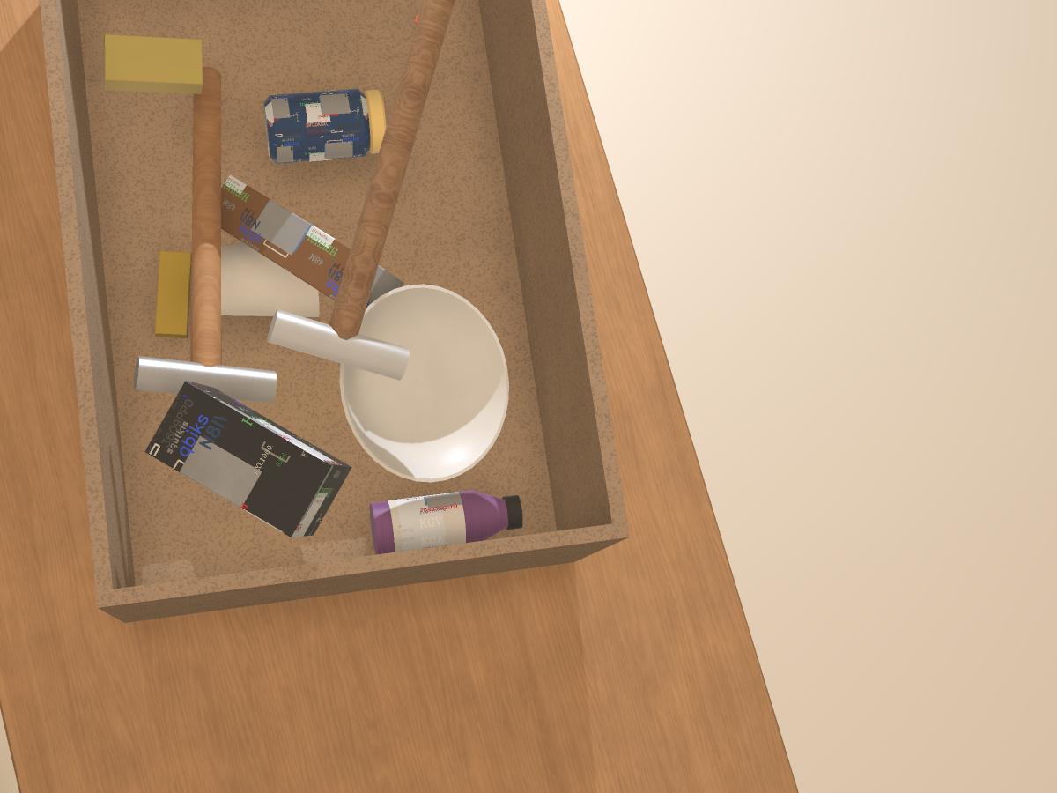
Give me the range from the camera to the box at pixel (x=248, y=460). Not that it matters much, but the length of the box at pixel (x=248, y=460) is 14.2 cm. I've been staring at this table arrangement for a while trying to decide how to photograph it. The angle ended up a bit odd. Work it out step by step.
True size ≈ 14.2 cm, as given
Edge pixels: (167, 413), (329, 506)
Size in the image = √((329 − 167)² + (506 − 413)²) = 187 px
Focal length ≈ 1520 px
Depth = focal length × true size ÷ size in the image = 1520 × 14.2 ÷ 187 = 115.4 cm
